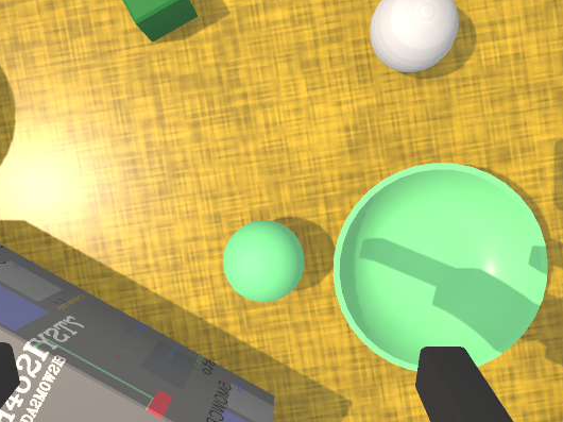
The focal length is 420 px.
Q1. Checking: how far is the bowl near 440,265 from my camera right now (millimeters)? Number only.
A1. 222

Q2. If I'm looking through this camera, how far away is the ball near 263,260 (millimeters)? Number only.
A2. 186

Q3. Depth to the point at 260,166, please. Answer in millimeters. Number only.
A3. 223

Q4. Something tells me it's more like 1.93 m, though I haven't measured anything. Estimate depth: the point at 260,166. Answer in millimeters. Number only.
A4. 223

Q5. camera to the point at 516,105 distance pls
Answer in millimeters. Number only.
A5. 220

